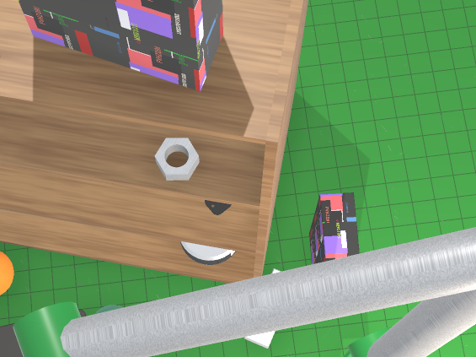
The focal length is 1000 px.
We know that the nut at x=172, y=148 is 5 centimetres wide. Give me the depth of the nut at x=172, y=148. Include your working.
Actual span = 5.0 cm (as stated)
Edge pixels: (155, 159), (198, 159)
Span in pixels = 198 - 155 = 43 px
Depth = focal length * actual span / span in pixels = 1000 * 5.0 / 43 = 116.3 cm
